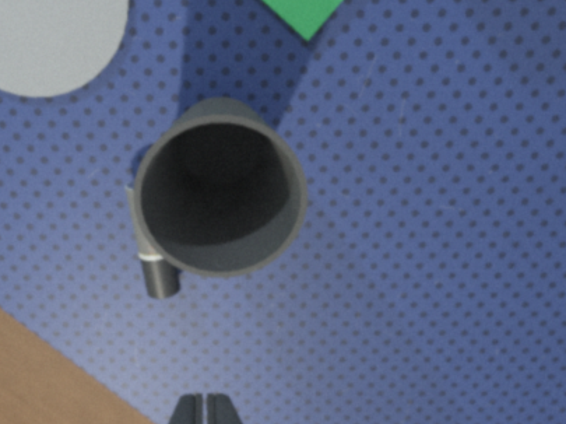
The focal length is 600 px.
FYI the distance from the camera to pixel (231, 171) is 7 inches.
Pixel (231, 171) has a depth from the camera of 7 inches.
